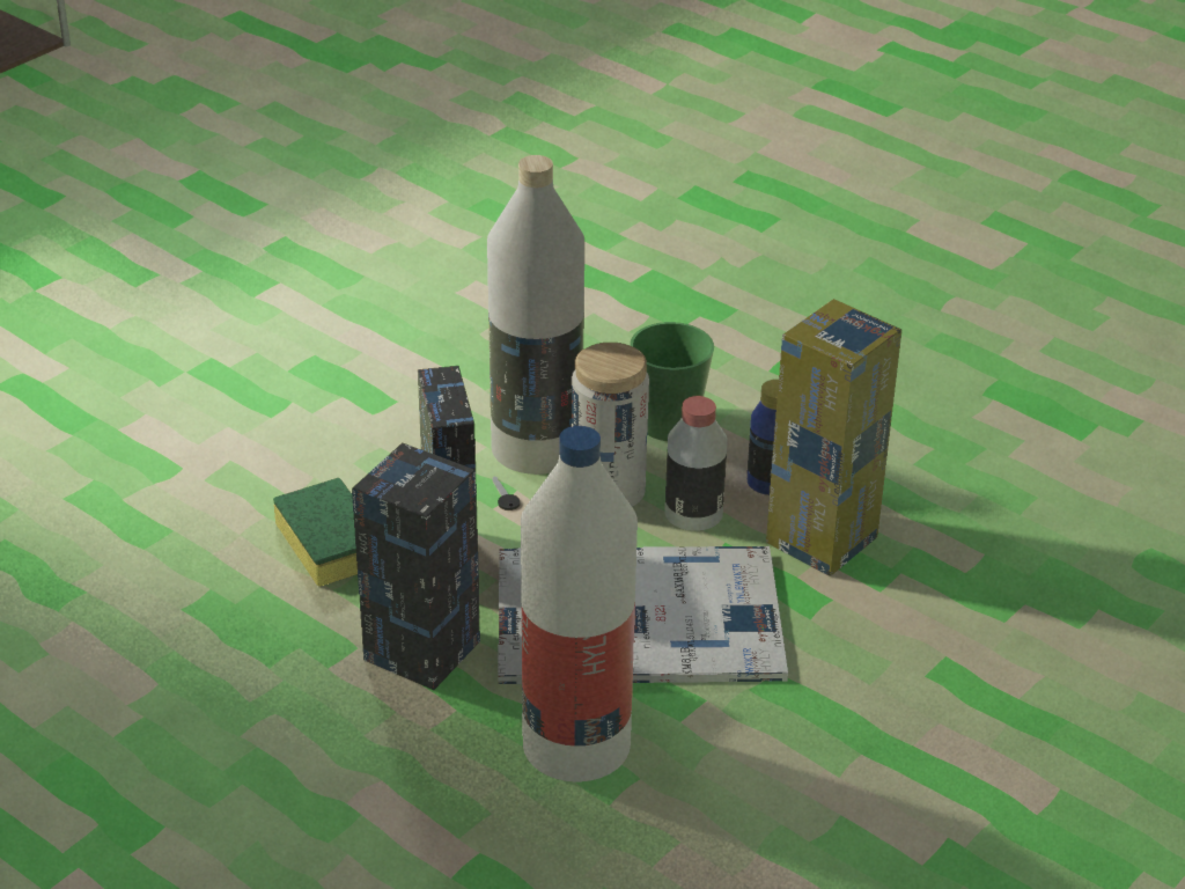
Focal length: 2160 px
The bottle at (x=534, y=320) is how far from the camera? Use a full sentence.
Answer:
The bottle at (x=534, y=320) sits 1.95 m from the camera.
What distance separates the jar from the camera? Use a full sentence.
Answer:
The jar sits 1.93 m from the camera.
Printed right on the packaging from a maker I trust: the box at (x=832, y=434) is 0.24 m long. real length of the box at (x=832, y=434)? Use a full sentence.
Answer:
The span of the box at (x=832, y=434) along its longest direction is 0.24 m.
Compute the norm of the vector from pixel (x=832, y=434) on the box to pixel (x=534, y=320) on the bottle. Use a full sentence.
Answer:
From pixel (x=832, y=434) on the box to pixel (x=534, y=320) on the bottle it is 0.29 m.
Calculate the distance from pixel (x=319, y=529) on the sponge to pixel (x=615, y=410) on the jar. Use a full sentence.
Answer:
Pixel (x=319, y=529) on the sponge and pixel (x=615, y=410) on the jar are 0.28 m apart.
